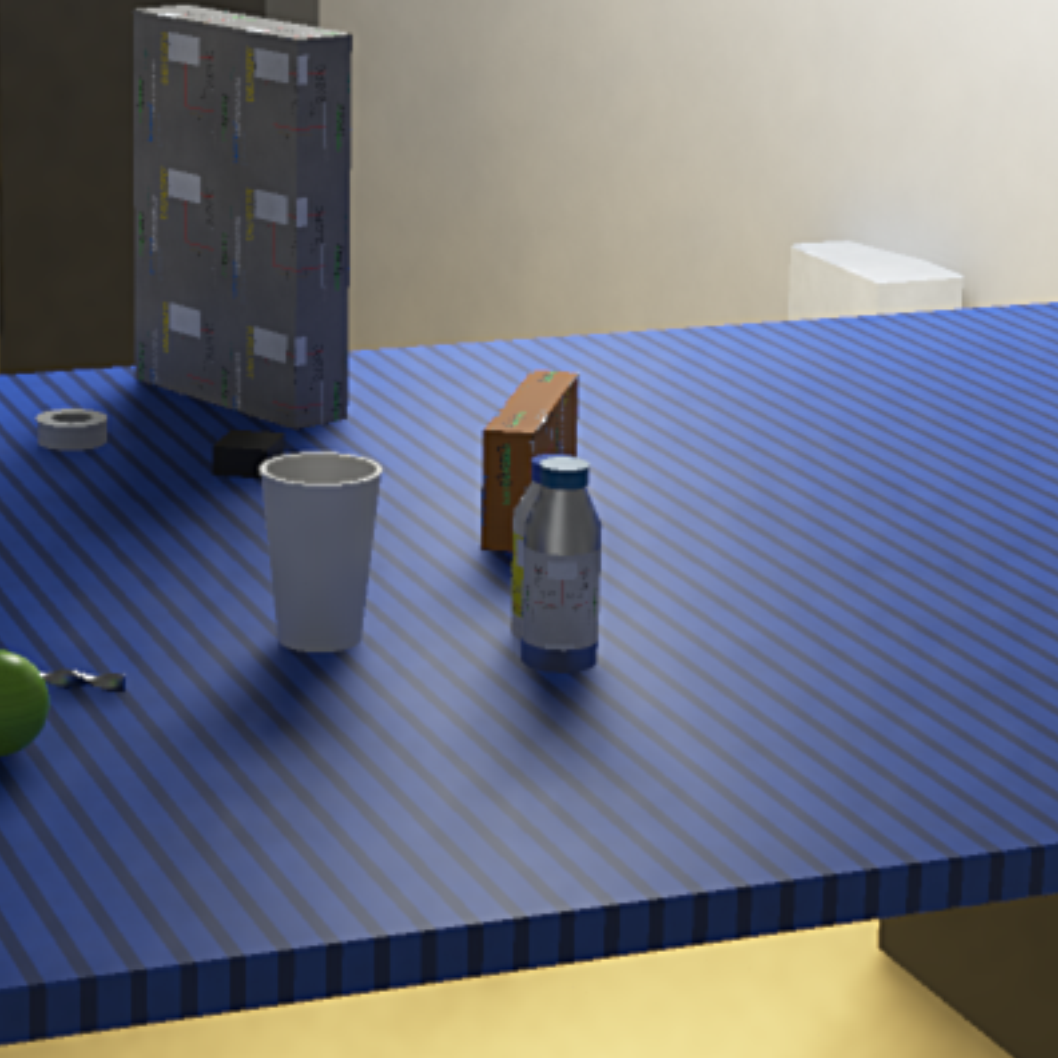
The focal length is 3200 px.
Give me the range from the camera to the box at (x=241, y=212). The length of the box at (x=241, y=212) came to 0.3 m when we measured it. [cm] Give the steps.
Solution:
Real size ≈ 30.0 cm (as stated)
Opposite edges: (243, 17), (243, 410)
Apparent size = 410 - 17 = 393 px
Distance = focal length * real size / apparent size = 3200 * 30.0 / 393 = 244.3 cm
